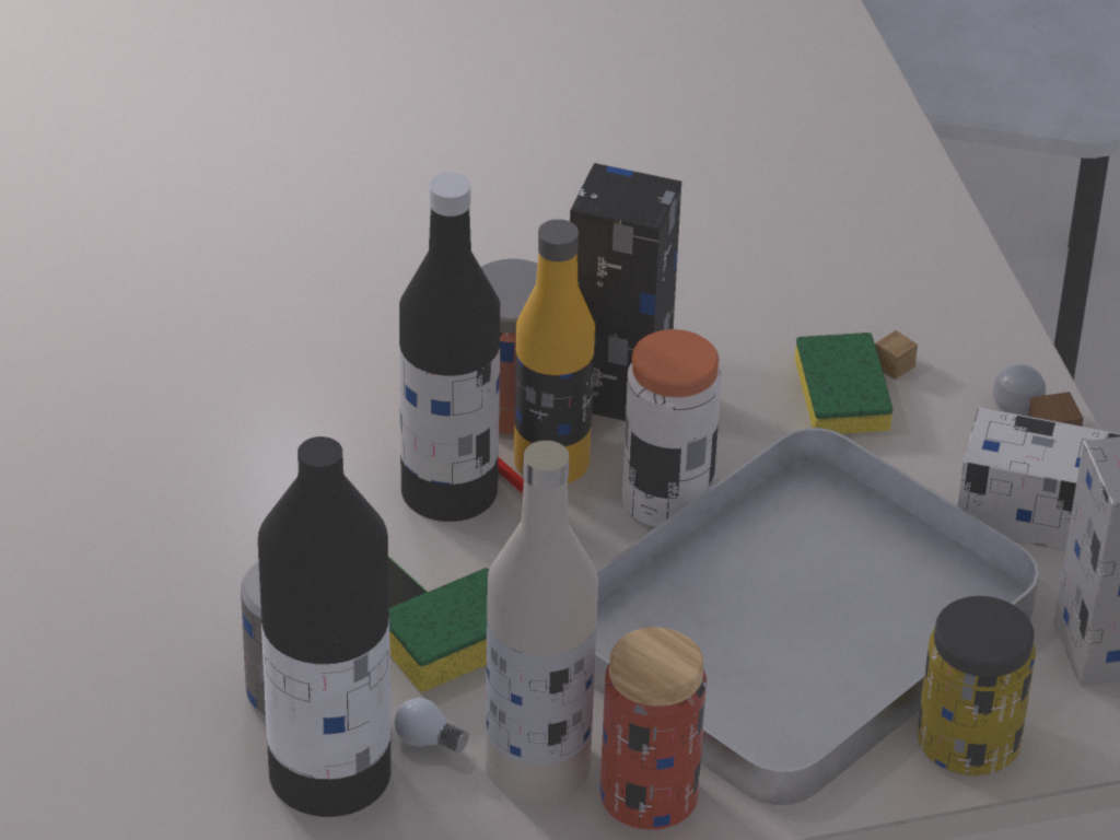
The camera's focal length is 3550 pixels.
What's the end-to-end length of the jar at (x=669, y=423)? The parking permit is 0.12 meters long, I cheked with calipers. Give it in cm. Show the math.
Distance from the camera ≈ 270.8 cm
Edge pixels: (665, 519), (677, 329)
Size in pixels = √((677 − 665)² + (519 − 329)²) = 190 px
Real size = distance from the camera × size in pixels / focal length = 270.8 × 190 / 3550 = 14.5 cm
